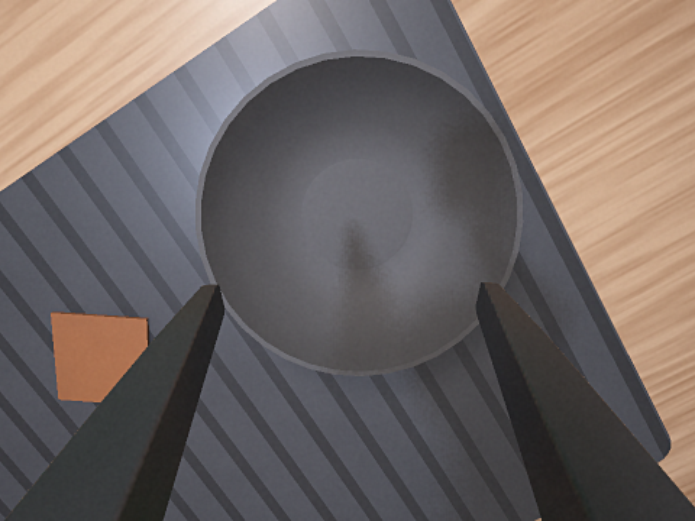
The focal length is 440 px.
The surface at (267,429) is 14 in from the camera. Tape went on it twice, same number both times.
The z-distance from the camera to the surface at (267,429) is 14 in.
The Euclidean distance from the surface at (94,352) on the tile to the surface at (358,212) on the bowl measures 9 in.
